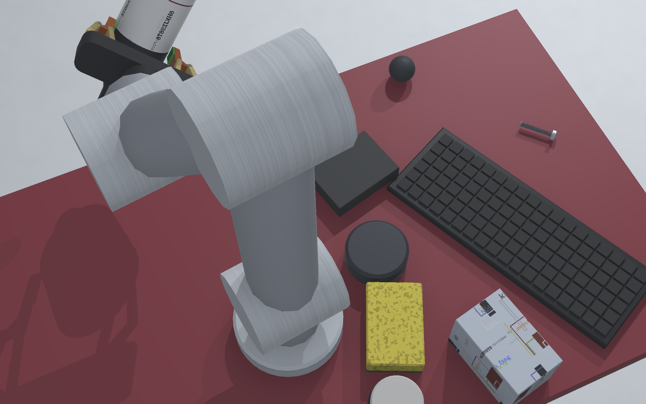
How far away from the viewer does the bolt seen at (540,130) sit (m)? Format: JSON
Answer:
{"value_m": 1.246}
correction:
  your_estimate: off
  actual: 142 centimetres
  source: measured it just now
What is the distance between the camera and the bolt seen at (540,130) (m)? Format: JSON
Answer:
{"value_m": 1.42}
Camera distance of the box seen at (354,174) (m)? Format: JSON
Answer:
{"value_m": 1.361}
